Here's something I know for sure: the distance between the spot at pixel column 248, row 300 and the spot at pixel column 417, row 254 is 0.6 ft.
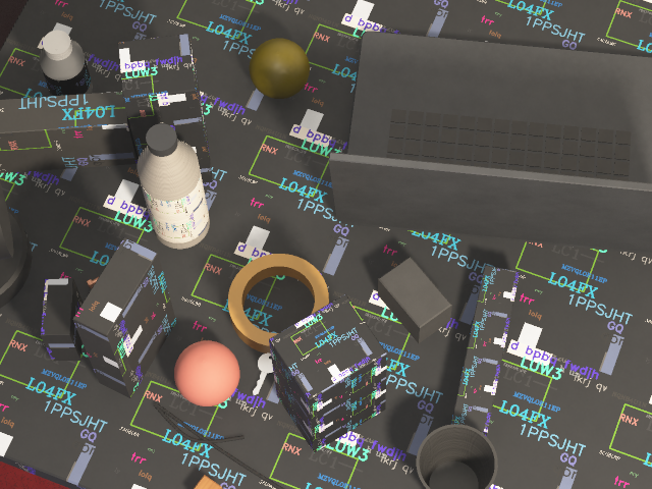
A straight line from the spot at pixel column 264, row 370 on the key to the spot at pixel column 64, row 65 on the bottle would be 1.3 ft long.
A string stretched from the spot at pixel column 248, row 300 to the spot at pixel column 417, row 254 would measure 0.6 ft.
